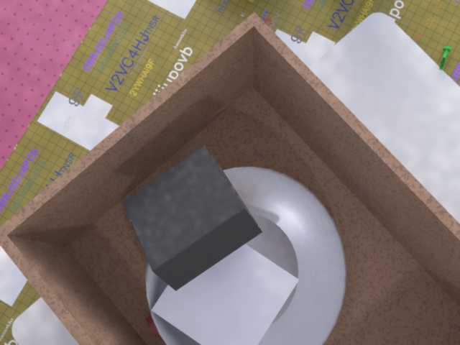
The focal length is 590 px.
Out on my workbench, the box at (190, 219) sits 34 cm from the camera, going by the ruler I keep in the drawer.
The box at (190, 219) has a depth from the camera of 34 cm.
